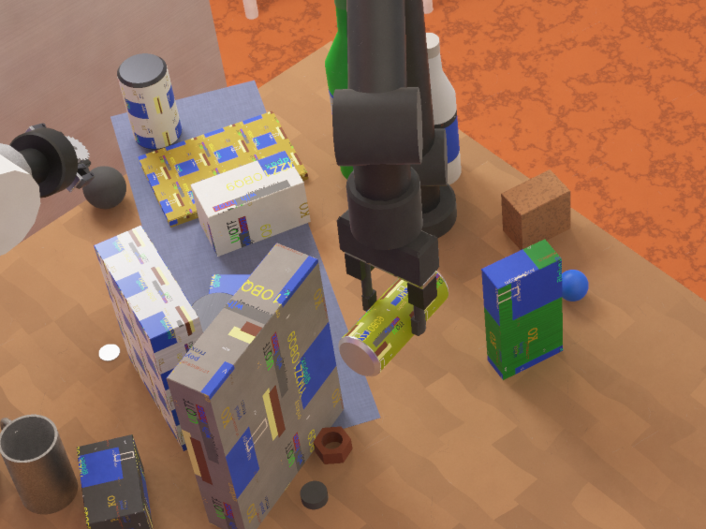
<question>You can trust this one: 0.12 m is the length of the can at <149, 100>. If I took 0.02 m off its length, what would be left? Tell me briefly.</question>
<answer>It works out to 0.1 m.</answer>
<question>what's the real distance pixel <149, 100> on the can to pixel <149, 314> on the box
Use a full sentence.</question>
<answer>As the crow flies, pixel <149, 100> on the can to pixel <149, 314> on the box is 0.44 m.</answer>
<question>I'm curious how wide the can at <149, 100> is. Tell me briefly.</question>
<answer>Width-wise, the can at <149, 100> comes in at 0.06 m.</answer>
